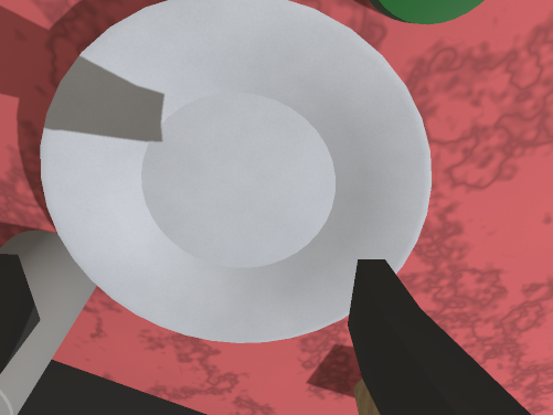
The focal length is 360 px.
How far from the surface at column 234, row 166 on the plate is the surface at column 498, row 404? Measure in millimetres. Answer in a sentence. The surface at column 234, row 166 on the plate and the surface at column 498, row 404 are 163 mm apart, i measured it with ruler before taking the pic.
The vector from the surface at column 234, row 166 on the plate to the surface at column 498, row 404 has a length of 163 mm.
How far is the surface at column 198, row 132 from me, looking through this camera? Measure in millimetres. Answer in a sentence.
The distance between the lens and the surface at column 198, row 132 is 197 mm.
